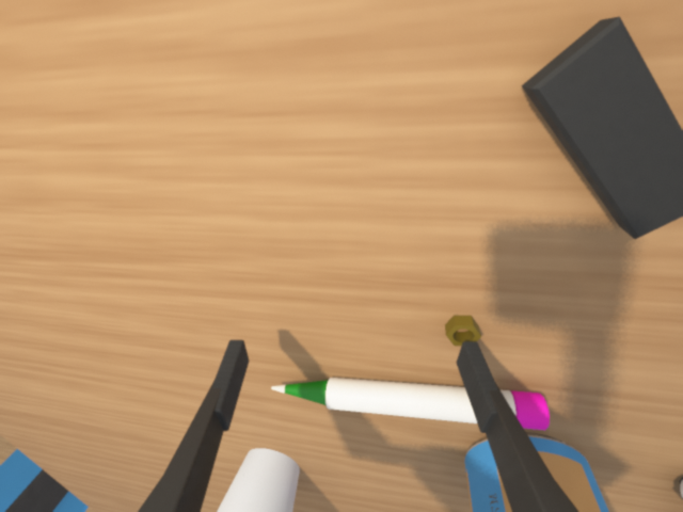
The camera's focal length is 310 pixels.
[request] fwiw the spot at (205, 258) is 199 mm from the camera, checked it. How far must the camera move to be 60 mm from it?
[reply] 139 mm
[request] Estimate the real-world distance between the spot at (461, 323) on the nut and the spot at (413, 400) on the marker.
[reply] 70 mm
